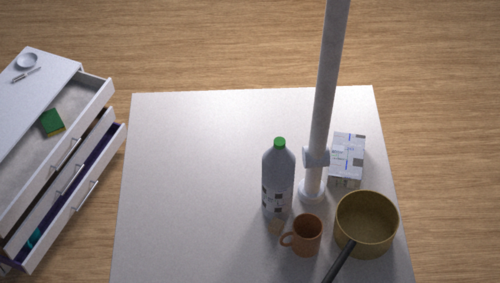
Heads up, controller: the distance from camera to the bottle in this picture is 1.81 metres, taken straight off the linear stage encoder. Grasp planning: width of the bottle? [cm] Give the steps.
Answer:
Depth = 181.0 cm (your figure)
Edge pixels: (261, 177), (293, 178)
Span in the image = sqrt((293 - 261)^2 + (178 - 177)^2) = 32 px
Focal length: about 590 px
True span = depth * span in the image / focal length = 181.0 * 32 / 590 = 9.8 cm
